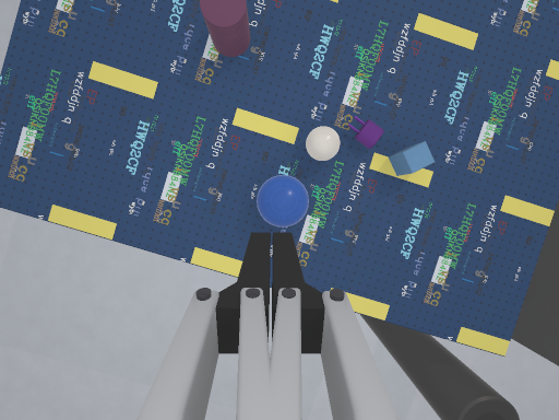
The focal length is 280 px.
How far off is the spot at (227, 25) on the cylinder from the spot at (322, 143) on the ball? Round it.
16 cm
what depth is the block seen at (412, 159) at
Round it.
34 cm
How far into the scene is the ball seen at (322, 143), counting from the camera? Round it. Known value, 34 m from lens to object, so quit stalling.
It looks closer to 34 cm, so I'd double-check that 34 m.
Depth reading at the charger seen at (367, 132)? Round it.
36 cm
